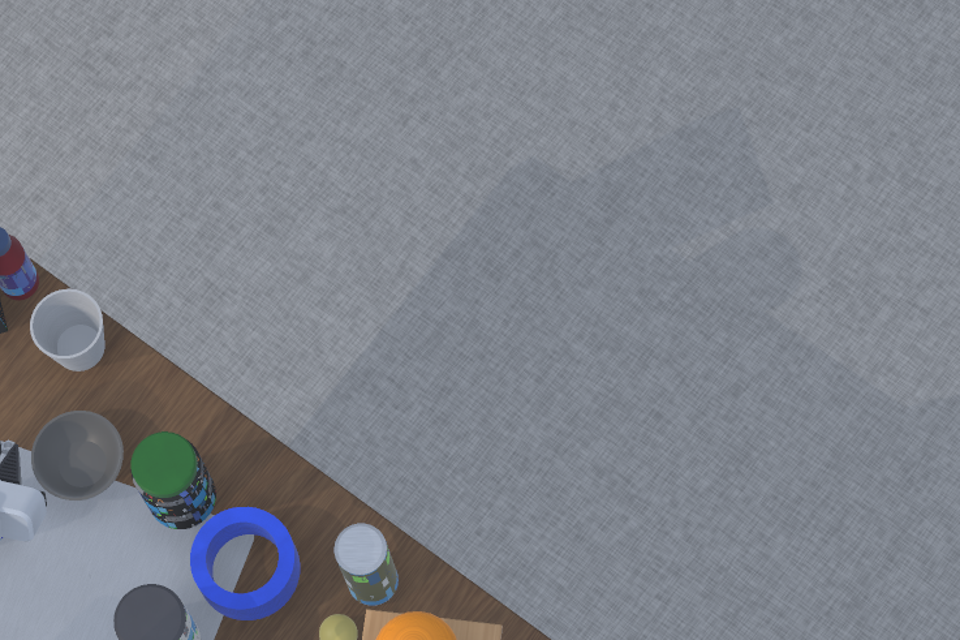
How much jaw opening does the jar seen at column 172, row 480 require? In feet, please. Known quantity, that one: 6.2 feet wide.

I think there's been a mix-up: it looks like 0.2 feet, not 6.2 feet.

